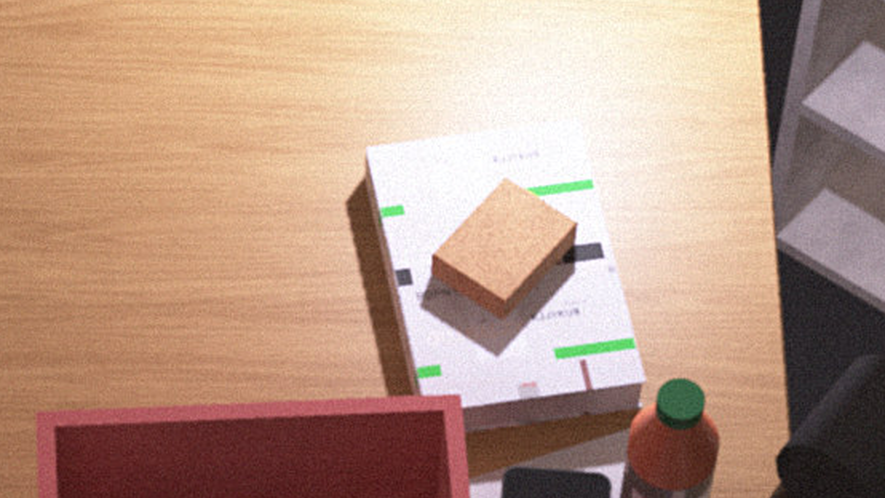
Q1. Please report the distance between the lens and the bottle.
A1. 2.68 meters

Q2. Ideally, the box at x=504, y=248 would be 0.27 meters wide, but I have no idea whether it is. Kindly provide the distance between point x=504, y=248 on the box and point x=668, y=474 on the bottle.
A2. 0.23 meters

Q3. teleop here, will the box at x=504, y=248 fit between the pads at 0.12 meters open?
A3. Yes

